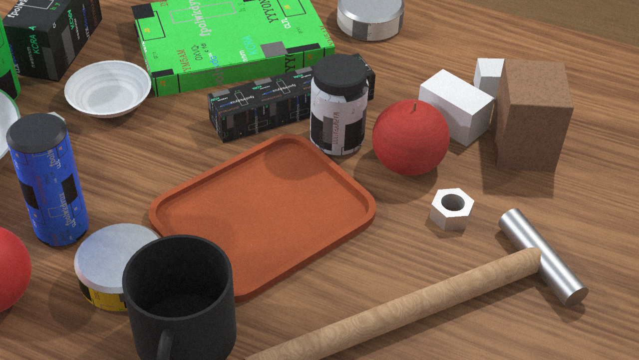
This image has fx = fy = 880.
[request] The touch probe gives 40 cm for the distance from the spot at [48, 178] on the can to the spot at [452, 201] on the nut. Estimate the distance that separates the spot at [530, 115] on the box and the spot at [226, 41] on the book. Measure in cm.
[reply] 38
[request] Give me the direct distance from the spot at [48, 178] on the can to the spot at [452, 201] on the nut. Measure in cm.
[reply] 40
